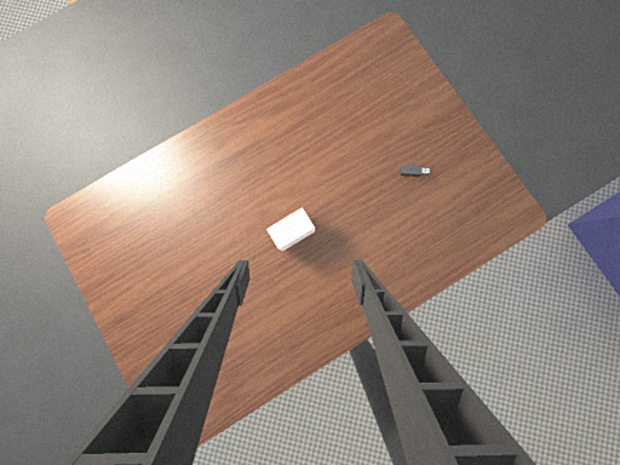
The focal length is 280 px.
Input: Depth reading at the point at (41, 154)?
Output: Around 451 mm
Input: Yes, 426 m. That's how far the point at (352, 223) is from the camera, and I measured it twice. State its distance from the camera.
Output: That 426 m doesn't fit this picture. I'd estimate 426 mm.
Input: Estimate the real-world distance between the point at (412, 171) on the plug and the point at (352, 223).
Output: Around 119 mm
